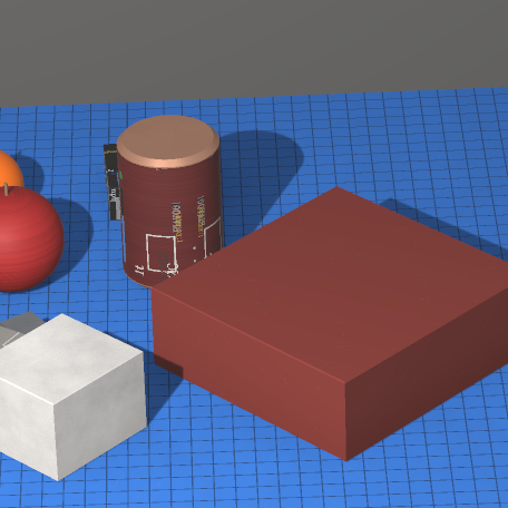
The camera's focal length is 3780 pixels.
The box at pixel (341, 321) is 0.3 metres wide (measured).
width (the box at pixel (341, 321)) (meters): 0.3
